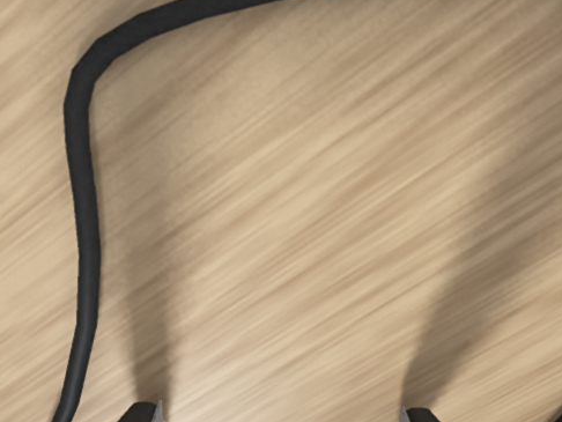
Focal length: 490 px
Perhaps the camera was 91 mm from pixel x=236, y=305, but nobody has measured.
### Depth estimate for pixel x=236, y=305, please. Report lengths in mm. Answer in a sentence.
It's 118 mm away.

